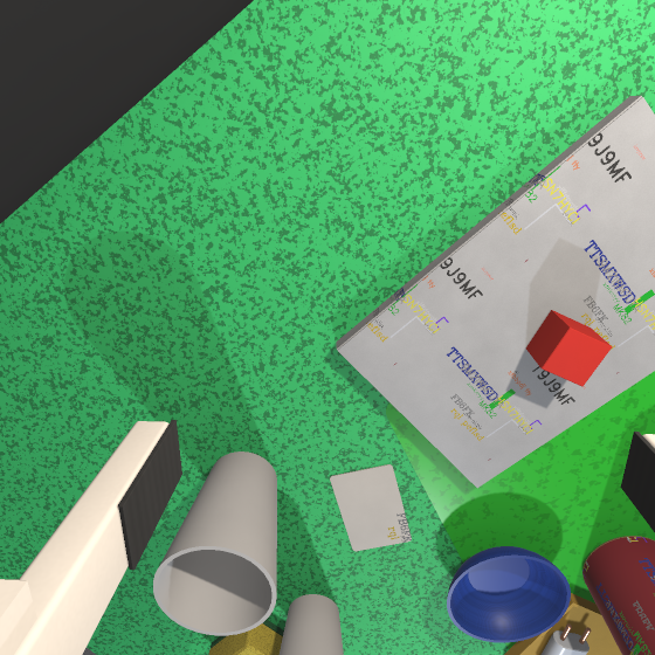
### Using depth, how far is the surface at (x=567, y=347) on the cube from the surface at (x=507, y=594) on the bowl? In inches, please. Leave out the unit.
10.8

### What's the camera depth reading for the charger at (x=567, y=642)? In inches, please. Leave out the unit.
19.3

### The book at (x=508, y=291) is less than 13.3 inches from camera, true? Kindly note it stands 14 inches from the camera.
no

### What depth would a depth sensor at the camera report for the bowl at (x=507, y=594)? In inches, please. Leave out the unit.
18.9

